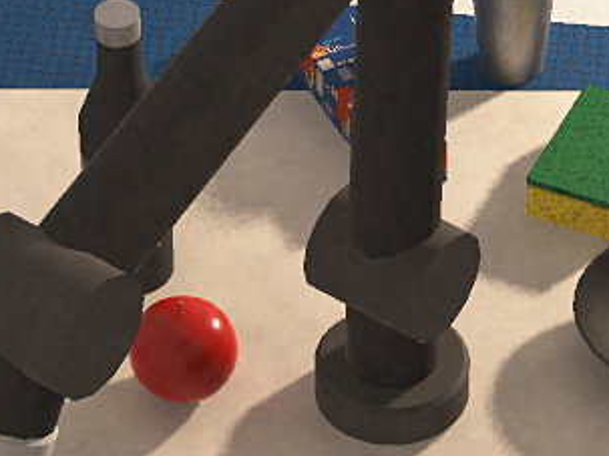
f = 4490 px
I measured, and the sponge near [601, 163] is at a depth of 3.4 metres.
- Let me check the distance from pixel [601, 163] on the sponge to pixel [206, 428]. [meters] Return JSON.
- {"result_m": 0.4}
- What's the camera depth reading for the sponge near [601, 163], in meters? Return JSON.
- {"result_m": 3.4}
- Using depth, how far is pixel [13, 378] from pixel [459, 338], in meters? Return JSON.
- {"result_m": 0.6}
